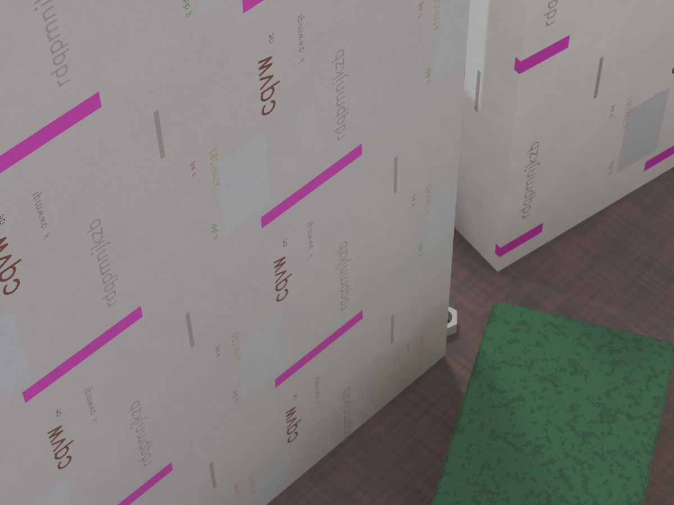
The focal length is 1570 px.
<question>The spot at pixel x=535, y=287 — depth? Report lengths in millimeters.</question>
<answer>538 mm</answer>
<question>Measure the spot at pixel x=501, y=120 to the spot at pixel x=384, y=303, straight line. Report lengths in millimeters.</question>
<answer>71 mm</answer>
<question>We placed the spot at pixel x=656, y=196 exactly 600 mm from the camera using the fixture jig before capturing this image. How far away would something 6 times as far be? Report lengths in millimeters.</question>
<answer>3600 mm</answer>
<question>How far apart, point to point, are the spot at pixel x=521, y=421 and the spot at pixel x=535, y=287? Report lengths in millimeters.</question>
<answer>93 mm</answer>
